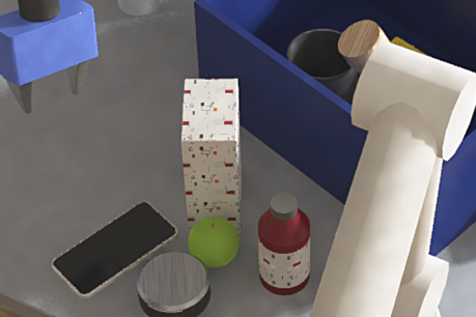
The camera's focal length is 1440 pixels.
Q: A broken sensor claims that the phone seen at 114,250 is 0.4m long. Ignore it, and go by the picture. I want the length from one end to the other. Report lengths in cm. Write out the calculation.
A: Distance from the camera ≈ 173.2 cm
Edge pixels: (66, 282), (163, 215)
Span in the image = √((163 - 66)² + (282 - 215)²) = 118 px
True span = distance from the camera · span in the image / focal length = 173.2 · 118 / 1440 = 14.2 cm
